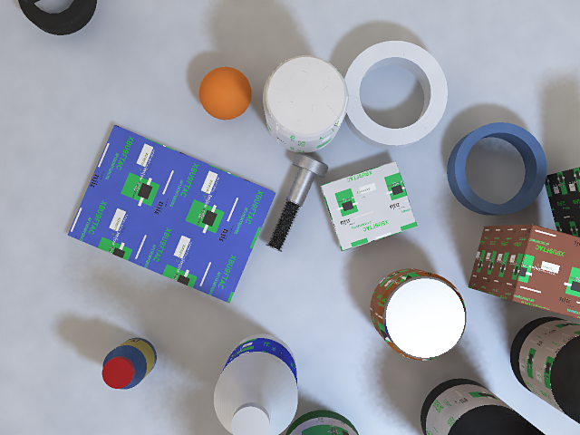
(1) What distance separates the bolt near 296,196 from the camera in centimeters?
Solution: 98.4 cm from the camera.
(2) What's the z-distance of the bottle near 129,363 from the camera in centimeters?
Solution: I'd say 89.3 cm.
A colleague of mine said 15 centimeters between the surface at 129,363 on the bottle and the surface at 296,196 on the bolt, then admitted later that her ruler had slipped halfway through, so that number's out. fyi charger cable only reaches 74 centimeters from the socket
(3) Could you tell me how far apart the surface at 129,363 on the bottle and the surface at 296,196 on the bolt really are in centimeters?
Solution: 25.1 cm
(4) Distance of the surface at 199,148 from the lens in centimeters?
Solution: Roughly 101.3 cm from the viewpoint.
